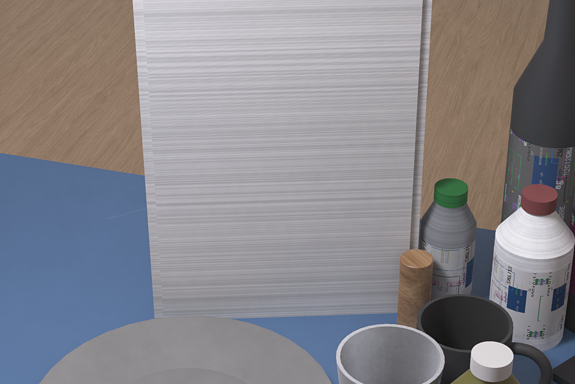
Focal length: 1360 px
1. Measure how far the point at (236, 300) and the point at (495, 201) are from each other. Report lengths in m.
1.392
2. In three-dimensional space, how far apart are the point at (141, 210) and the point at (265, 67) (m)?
0.342
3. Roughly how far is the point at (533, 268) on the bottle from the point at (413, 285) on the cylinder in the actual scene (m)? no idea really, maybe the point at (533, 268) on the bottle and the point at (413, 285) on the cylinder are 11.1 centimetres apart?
0.109
